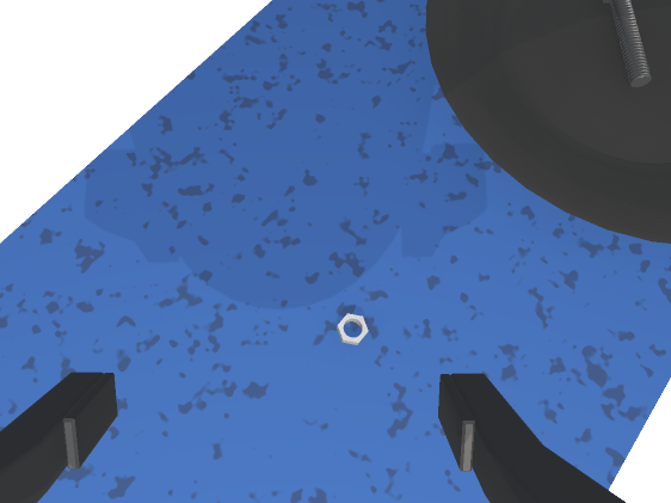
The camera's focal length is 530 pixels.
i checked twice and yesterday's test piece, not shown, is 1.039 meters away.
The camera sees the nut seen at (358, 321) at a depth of 0.189 meters.
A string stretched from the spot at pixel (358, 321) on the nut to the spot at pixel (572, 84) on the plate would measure 0.141 meters.
